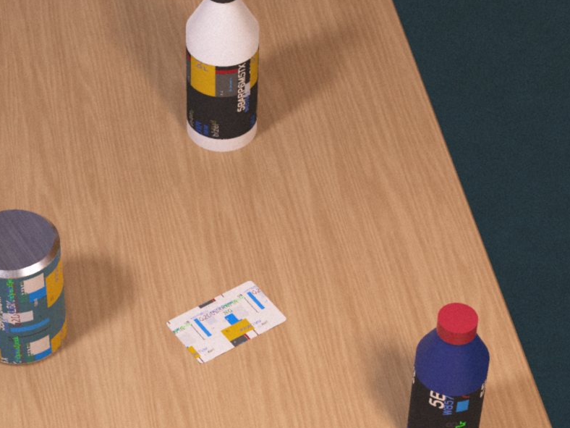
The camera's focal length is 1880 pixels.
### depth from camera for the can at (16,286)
Around 1.45m

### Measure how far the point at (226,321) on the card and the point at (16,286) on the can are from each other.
Around 0.19m

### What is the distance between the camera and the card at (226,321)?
Around 1.56m

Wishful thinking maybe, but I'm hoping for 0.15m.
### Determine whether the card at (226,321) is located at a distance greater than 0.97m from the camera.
Yes

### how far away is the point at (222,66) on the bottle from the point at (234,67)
Around 0.01m

